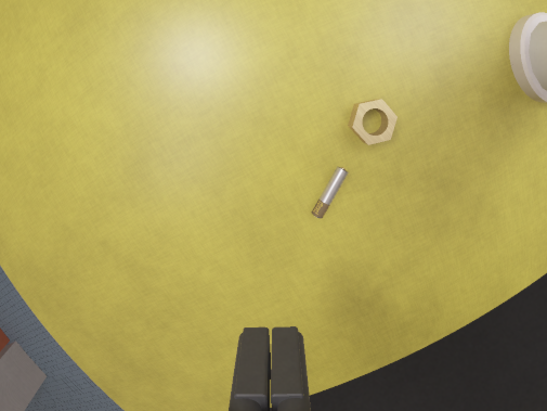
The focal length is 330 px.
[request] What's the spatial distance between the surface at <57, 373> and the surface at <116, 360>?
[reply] approximately 165.7 cm
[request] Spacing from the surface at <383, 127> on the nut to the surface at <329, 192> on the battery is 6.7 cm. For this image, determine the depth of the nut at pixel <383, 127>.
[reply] approximately 23.7 cm
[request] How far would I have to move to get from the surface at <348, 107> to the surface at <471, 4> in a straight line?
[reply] approximately 15.4 cm
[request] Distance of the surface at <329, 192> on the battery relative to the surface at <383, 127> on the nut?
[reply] 6.7 cm
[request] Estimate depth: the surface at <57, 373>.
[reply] approximately 138 cm
